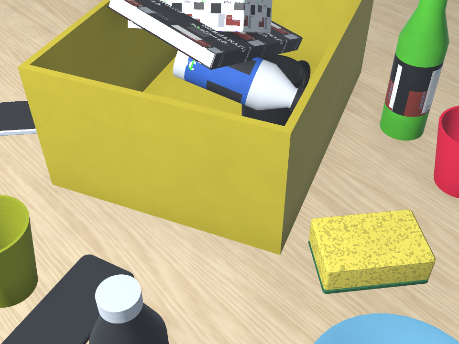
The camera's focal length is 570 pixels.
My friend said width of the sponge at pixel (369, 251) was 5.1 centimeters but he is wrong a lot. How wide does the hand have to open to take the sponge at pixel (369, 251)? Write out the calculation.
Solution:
Depth ~ 60.1 cm
Endpoints: (368, 213), (376, 288)
Span in pixels = sqrt((376 - 368)**2 + (288 - 213)**2) = 75 px
True span = depth * span in pixels / focal length = 60.1 * 75 / 570 = 7.9 cm
